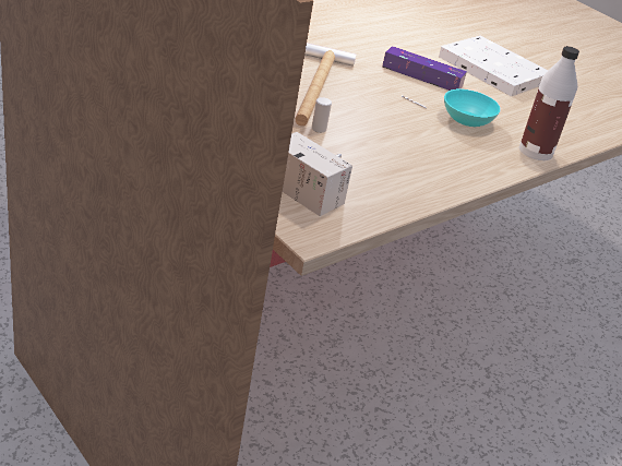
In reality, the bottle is 6 centimetres wide.
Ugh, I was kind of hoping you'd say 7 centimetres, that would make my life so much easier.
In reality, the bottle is 6 centimetres wide.
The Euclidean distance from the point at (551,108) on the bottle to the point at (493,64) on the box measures 37 centimetres.
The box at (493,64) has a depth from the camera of 196 centimetres.
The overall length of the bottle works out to 23 centimetres.
